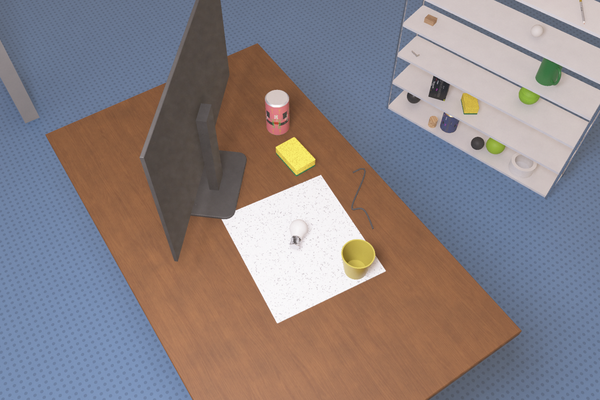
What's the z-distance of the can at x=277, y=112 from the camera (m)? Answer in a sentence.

It's 1.66m away.

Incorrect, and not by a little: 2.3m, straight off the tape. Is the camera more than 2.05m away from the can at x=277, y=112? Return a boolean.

True

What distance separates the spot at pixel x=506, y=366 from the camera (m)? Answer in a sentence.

That's 2.93m.

